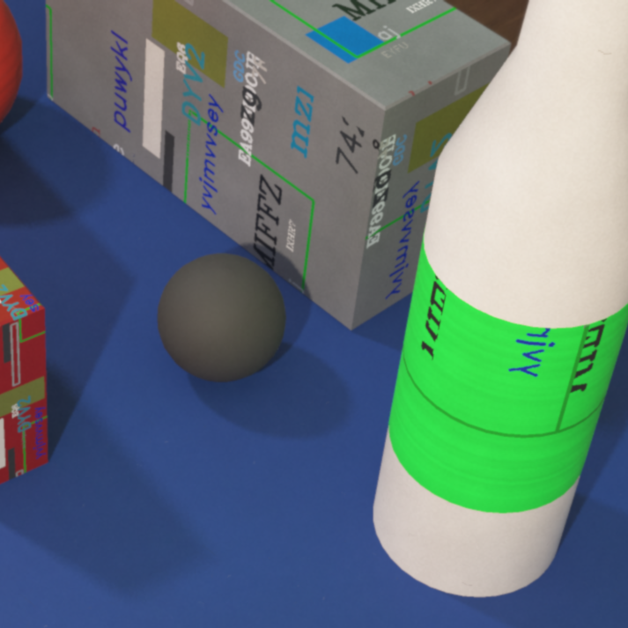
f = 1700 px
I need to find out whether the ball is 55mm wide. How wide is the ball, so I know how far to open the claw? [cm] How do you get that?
Distance ≈ 55.7 cm
Edges: (158, 317), (285, 317)
Apparent size = 285 - 158 = 127 px
Real size = distance * apparent size / focal length = 55.7 * 127 / 1700 = 4.2 cm
